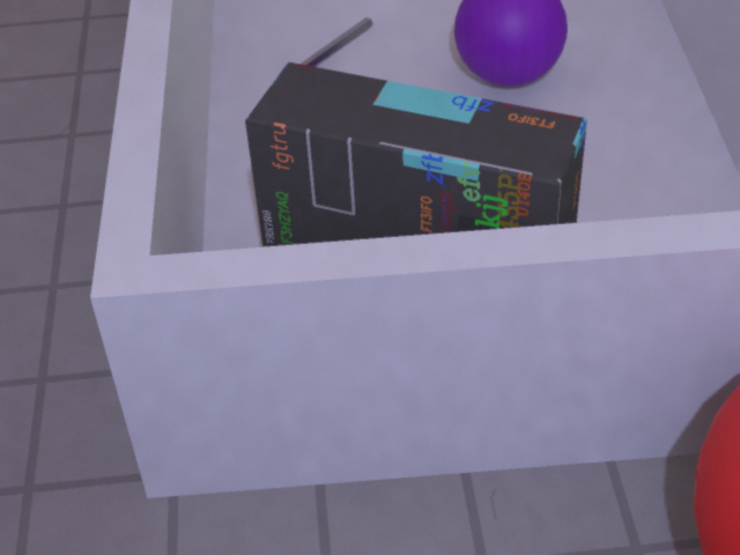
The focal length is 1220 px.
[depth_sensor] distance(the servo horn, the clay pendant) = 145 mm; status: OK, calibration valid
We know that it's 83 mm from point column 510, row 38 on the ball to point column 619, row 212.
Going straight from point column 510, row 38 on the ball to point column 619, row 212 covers 83 mm.
